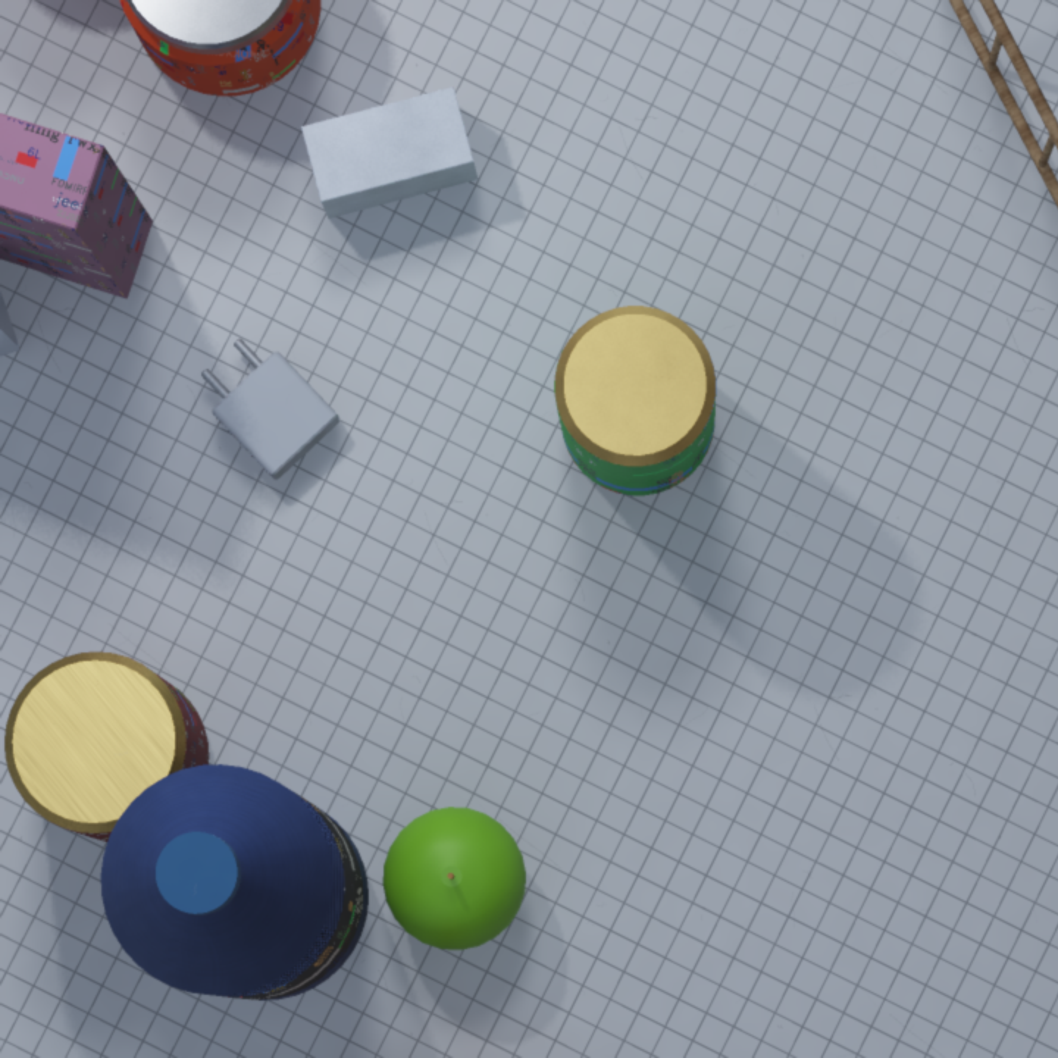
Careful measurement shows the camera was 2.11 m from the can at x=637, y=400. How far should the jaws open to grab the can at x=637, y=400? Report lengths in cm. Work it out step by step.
Depth ≈ 211.0 cm (as stated)
Edges: (556, 400), (714, 400)
Apparent size = 714 - 556 = 158 px
Focal length ≈ 5180 px
Physical size = depth · apparent size / focal length = 211.0 · 158 / 5180 = 6.4 cm
